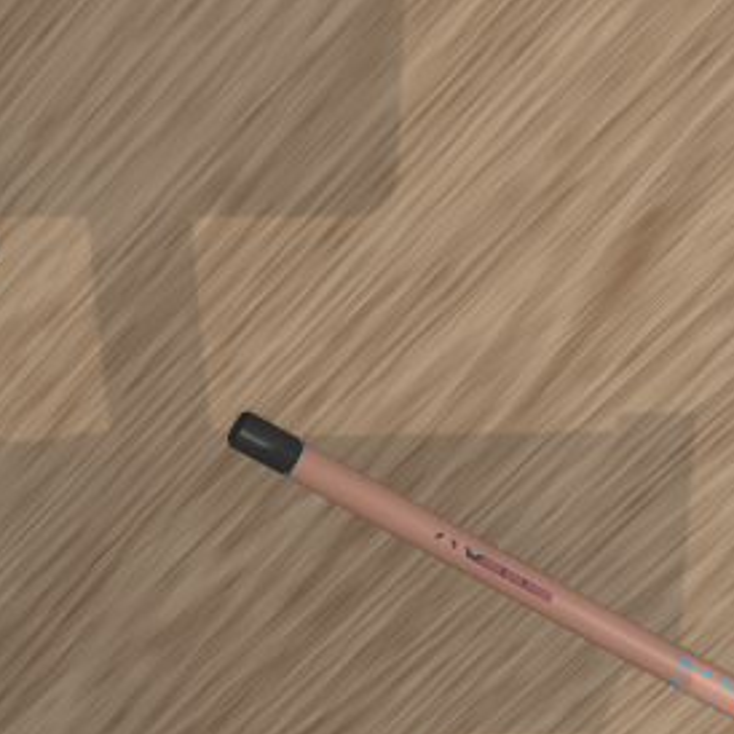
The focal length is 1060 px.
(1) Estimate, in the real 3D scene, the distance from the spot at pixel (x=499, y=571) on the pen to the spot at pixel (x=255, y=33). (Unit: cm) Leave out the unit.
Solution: 10.8
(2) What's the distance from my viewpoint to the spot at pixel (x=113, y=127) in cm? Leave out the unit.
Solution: 18
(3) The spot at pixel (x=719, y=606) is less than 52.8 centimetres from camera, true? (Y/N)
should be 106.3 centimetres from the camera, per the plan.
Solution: Y
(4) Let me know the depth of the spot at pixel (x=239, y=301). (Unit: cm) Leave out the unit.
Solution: 19.2
